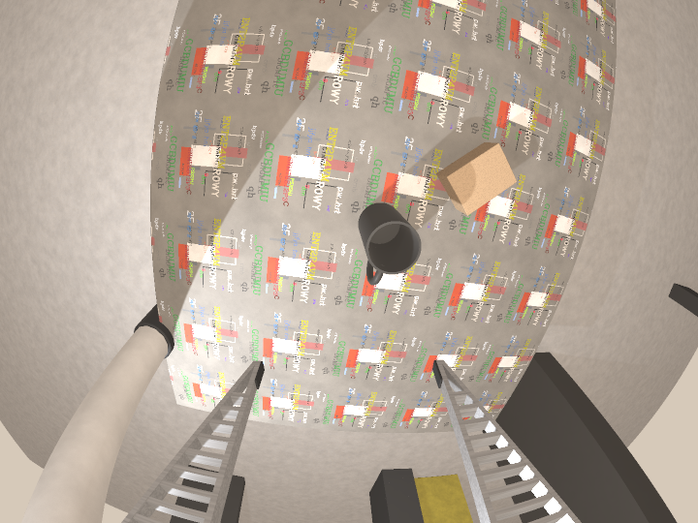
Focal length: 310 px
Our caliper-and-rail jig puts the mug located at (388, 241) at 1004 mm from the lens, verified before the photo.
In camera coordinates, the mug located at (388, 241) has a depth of 1004 mm.
